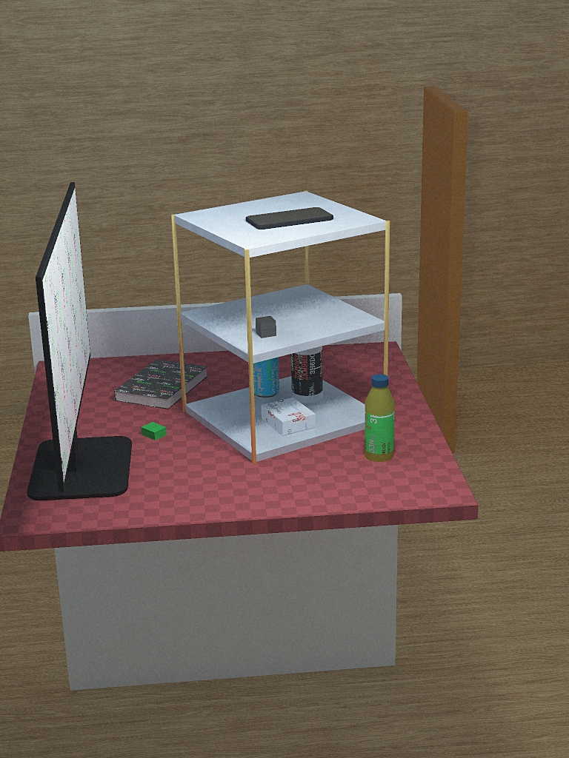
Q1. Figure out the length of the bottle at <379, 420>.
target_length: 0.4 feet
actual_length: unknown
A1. I'd say 0.5 feet.

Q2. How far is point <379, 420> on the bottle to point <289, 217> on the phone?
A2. I get 1.3 feet.

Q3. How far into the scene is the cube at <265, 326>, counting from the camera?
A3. About 7 feet.

